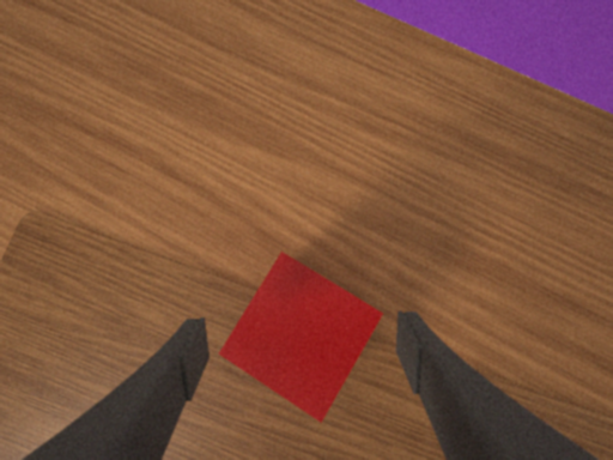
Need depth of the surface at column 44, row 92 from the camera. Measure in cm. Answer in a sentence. The range from the camera to the surface at column 44, row 92 is 22.8 centimeters.
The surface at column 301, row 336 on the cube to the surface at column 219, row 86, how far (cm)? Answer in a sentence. The surface at column 301, row 336 on the cube and the surface at column 219, row 86 are 16.8 centimeters apart.
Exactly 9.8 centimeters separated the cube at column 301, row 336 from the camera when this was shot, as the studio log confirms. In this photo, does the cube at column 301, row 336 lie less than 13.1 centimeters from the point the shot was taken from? yep
